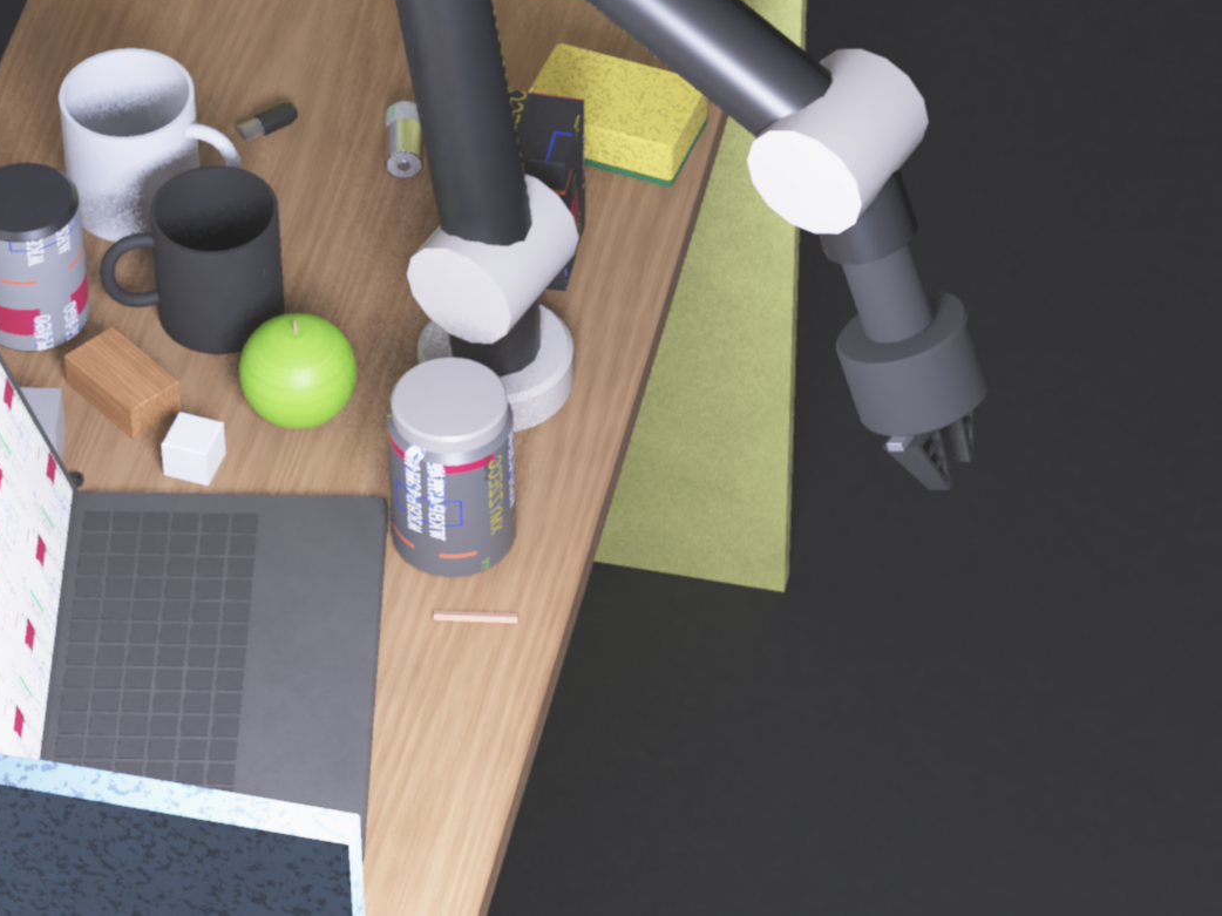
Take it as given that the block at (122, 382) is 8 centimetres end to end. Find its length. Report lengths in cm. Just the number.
8
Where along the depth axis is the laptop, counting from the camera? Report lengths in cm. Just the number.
376
